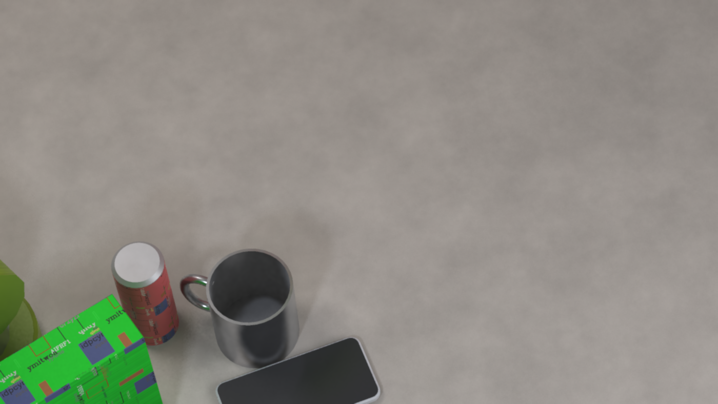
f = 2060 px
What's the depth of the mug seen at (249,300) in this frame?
2.16 m.
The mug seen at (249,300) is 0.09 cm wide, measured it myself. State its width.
About 0.09 m, going by the photo. Is 0.09 cm a typo?
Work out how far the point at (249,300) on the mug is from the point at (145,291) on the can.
0.16 m.
